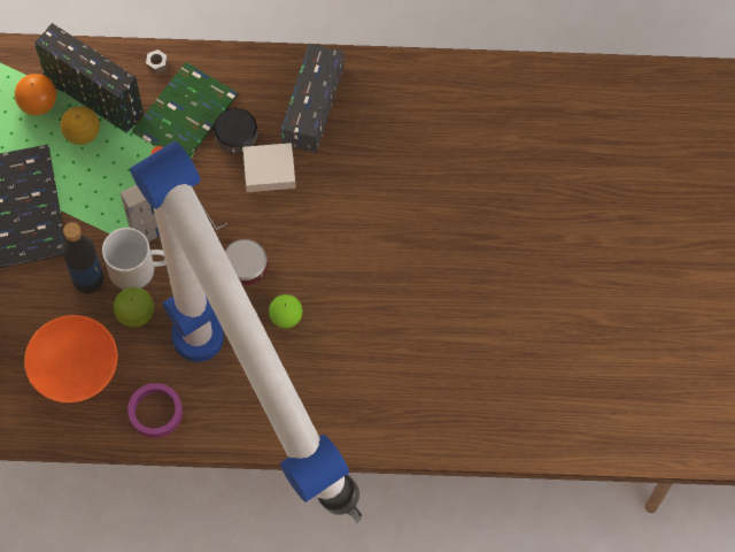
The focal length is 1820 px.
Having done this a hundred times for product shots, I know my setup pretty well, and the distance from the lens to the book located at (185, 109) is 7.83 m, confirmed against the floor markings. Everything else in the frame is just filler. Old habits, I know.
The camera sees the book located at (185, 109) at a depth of 7.83 m.
